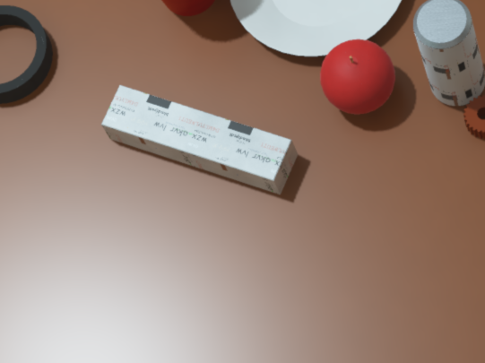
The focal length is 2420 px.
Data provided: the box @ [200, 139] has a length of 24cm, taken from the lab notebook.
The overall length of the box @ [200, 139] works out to 24cm.
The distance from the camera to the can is 281cm.
